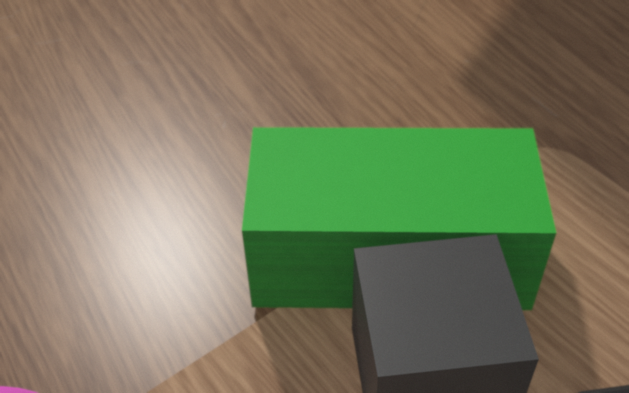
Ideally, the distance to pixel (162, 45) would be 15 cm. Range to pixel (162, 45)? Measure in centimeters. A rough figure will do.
36 cm

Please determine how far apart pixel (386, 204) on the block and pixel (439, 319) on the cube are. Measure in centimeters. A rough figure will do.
4 cm

